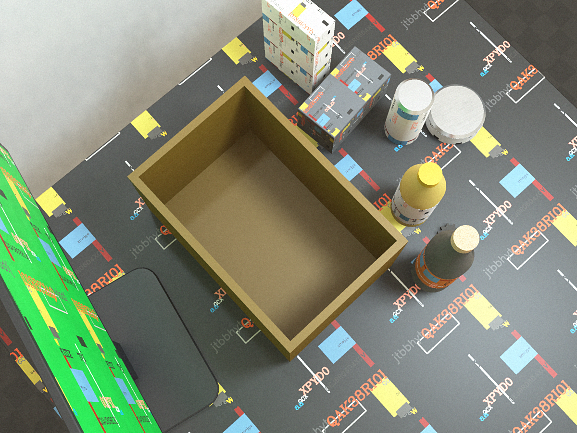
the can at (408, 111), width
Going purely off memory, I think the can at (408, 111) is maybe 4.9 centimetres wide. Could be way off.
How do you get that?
Distance ≈ 109.6 cm
Opposite edges: (391, 105), (426, 117)
Apparent size = √((426 - 391)² + (117 - 105)²) = 37 px
Focal length ≈ 810 px
Real size = distance × apparent size / focal length = 109.6 × 37 / 810 = 5.0 cm
